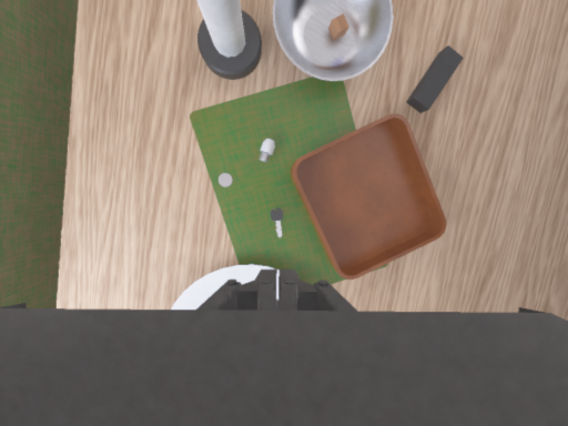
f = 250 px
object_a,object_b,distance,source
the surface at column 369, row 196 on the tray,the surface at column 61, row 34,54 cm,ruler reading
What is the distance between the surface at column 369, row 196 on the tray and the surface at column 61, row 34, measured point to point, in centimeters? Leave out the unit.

54

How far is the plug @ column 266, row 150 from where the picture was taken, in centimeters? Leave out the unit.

27.5

